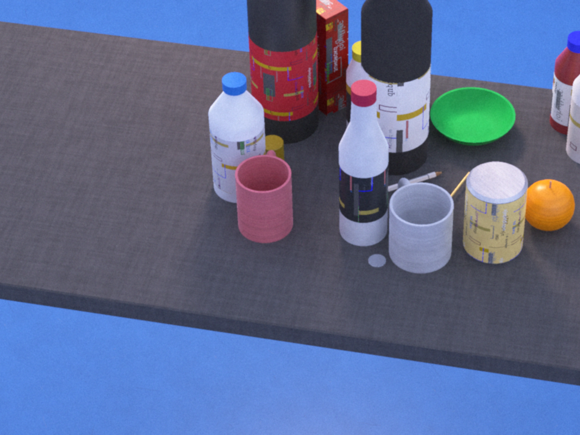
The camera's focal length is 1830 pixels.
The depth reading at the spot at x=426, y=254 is 2.21 m.
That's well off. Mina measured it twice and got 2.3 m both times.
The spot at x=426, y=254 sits 2.3 m from the camera.
